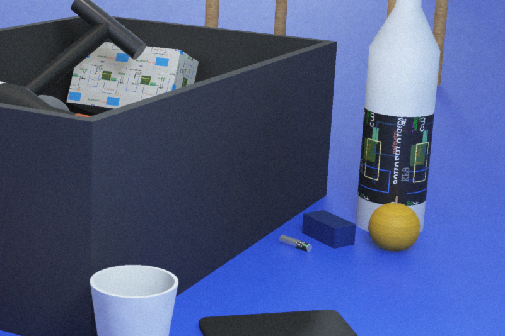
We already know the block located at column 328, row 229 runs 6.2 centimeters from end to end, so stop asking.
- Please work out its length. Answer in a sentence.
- The overall length of the block located at column 328, row 229 works out to 6.2 centimeters.
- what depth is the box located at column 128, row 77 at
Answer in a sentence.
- Along the camera's viewing axis, the box located at column 128, row 77 is 126.6 centimeters out.
